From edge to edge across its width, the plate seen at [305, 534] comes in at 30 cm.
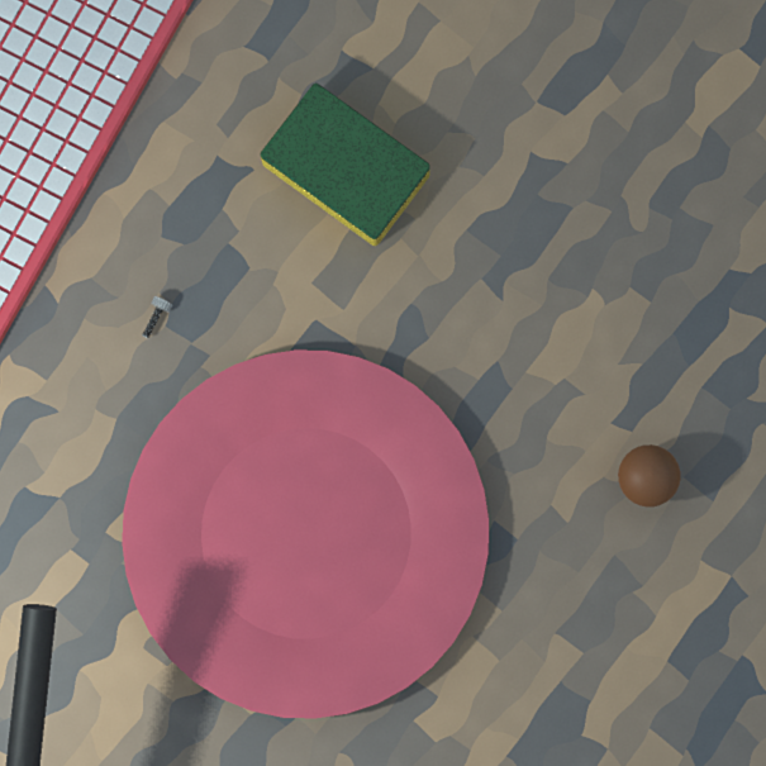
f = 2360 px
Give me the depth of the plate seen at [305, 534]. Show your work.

Physical size = 30.0 cm (from the question)
Edge pixels: (123, 534), (488, 534)
Size in pixels = 488 - 123 = 365 px
Distance from the camera = focal length · physical size / size in pixels = 2360 · 30.0 / 365 = 194.0 cm
